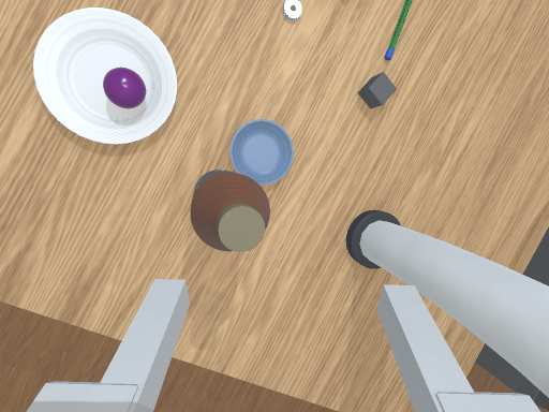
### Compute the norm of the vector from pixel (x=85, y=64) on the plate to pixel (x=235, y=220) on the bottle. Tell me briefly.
Close to 29cm.

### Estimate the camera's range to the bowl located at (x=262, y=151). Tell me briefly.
Approximately 39cm.

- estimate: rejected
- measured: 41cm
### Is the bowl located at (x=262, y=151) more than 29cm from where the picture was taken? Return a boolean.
True

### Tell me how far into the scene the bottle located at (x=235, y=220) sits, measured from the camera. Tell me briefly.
19cm.

